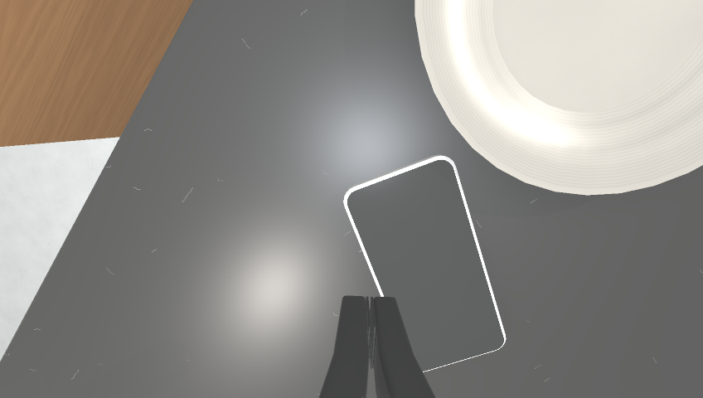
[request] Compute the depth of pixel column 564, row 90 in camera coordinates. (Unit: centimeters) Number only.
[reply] 16.5
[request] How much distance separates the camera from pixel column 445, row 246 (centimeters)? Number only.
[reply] 18.5
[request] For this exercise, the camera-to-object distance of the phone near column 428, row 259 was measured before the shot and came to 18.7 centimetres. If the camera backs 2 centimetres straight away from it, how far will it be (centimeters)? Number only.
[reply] 20.7
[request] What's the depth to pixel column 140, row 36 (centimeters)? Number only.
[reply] 56.3
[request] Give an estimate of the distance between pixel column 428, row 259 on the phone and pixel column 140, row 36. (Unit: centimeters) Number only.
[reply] 67.8
